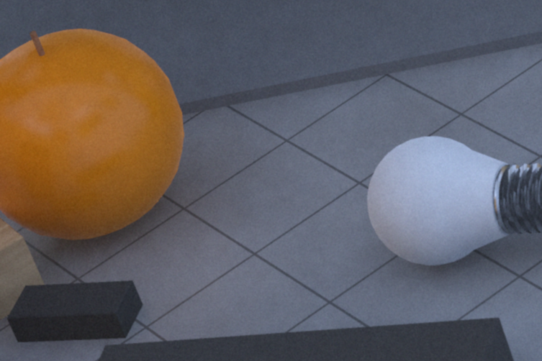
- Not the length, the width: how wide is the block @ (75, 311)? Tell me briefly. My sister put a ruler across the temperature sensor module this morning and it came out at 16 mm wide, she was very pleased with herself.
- 22 mm, roughly.
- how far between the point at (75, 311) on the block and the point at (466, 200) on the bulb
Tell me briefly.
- I'd say 159 mm.
